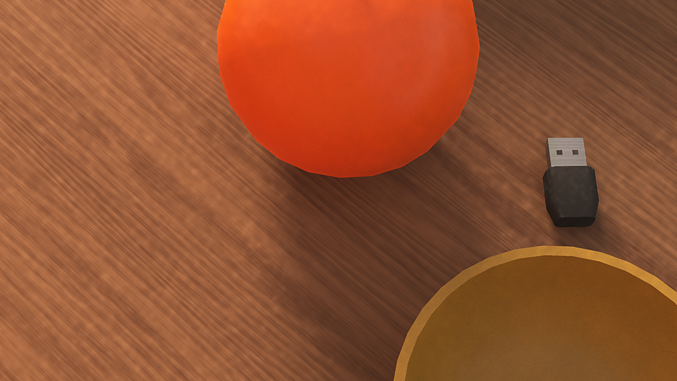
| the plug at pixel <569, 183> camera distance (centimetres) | 34 |
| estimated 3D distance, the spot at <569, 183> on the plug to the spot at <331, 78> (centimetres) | 9.5 |
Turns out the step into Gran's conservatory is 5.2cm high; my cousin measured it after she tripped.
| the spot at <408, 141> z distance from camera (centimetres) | 30.7 |
